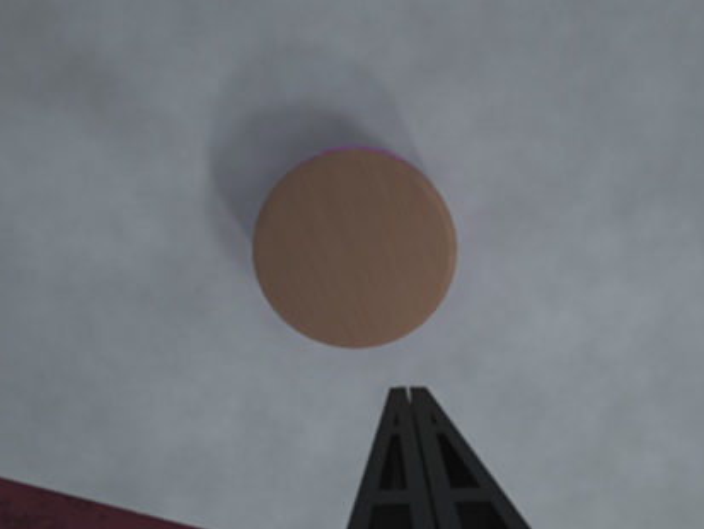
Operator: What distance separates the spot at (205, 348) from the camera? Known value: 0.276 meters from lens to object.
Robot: 0.276 meters
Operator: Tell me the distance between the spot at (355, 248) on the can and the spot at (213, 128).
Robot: 0.085 meters
